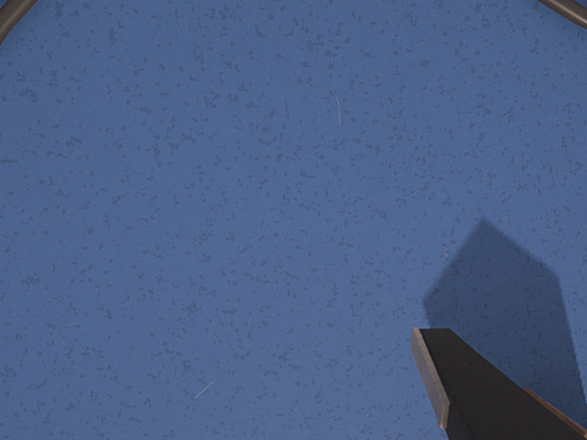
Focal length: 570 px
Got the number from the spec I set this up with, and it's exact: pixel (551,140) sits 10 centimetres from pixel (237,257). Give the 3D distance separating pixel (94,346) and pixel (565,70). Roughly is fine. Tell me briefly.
Straight line: 16 centimetres.
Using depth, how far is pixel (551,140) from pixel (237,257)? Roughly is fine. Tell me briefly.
I get 10 centimetres.
